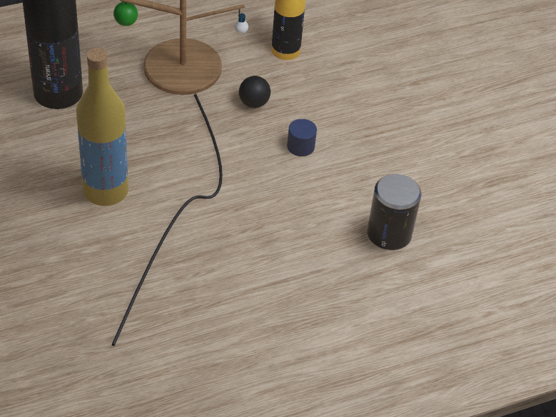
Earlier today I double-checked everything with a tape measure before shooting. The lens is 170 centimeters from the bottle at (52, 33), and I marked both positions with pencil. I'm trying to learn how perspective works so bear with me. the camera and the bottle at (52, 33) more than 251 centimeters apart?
No.

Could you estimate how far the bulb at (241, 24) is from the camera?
181 centimeters.

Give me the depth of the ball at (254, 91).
180 centimeters.

